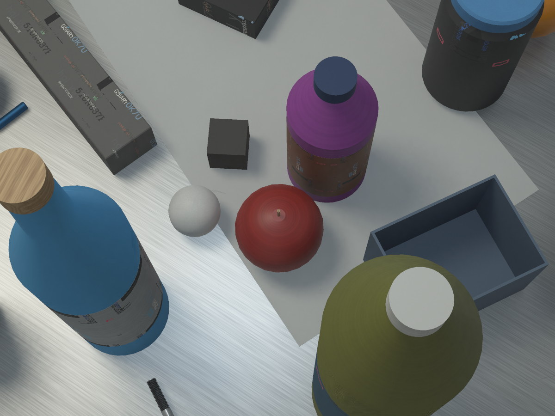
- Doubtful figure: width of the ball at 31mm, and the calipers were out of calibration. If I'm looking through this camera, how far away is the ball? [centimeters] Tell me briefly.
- Roughly 71.3cm.
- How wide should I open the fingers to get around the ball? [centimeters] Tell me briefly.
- 4.1cm, roughly.
